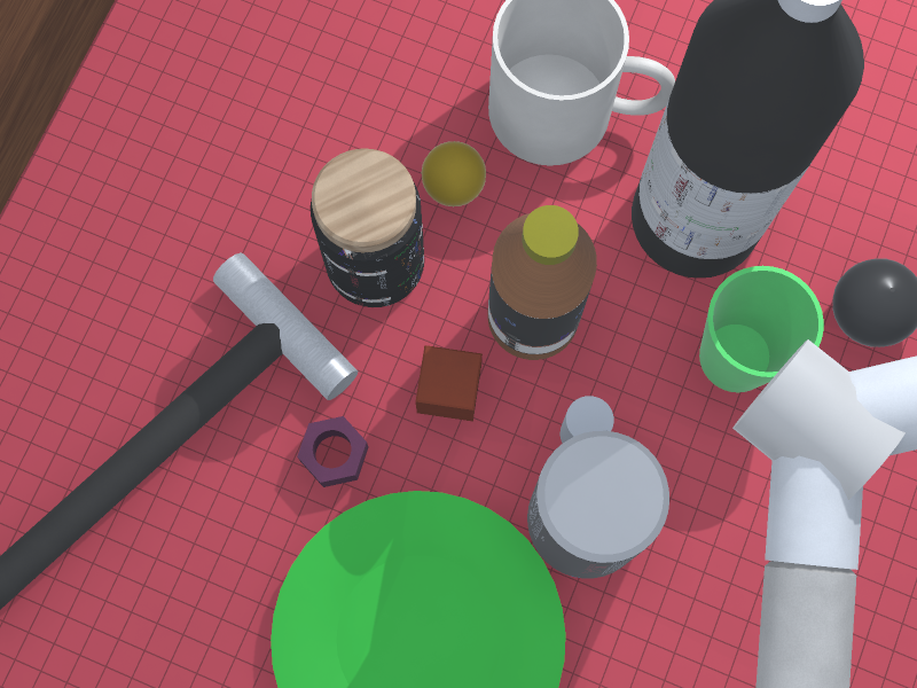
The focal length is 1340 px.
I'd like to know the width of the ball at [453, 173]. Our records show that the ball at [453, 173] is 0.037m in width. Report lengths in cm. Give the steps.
Real size ≈ 3.7 cm (from the question)
Answer: 3.7 cm
